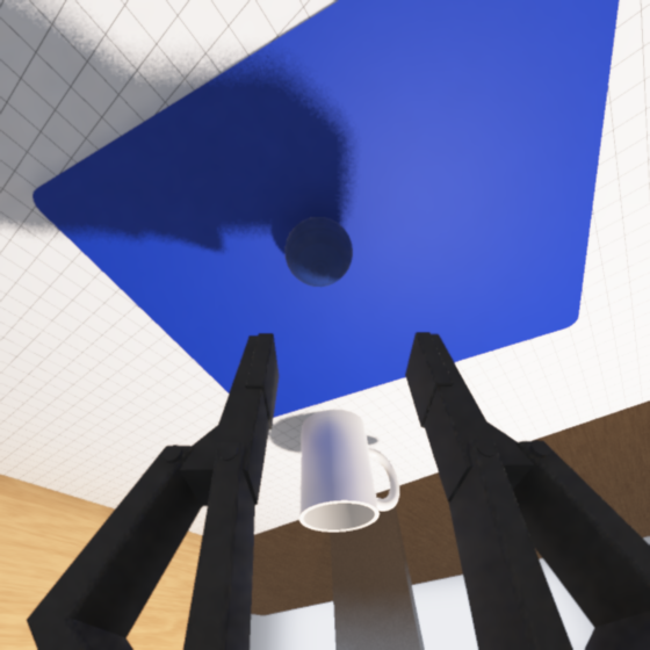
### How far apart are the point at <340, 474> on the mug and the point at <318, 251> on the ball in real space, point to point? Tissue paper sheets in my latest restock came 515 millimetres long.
203 millimetres

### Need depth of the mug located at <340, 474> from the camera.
270 millimetres

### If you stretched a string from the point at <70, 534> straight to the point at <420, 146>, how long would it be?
602 millimetres

